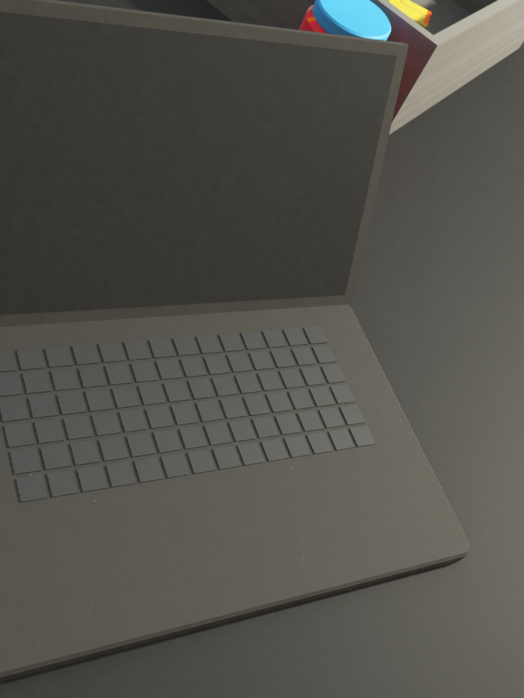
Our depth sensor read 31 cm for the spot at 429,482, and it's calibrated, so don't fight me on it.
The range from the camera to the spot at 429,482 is 31 cm.
